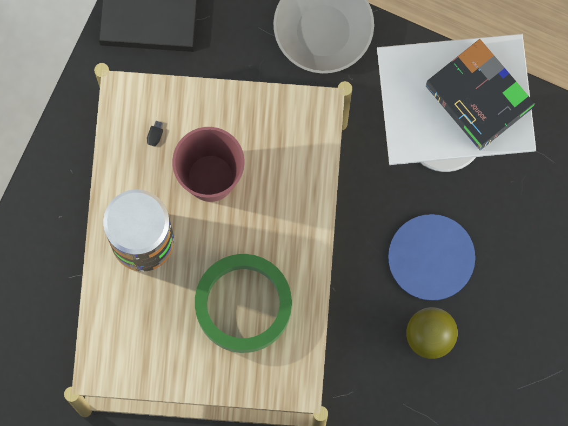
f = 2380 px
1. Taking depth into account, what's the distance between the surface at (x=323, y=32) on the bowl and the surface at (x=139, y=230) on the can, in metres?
0.45m
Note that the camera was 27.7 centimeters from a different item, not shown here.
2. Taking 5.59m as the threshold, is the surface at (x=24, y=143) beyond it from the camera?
no
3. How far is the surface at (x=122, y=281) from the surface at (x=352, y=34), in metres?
0.43m
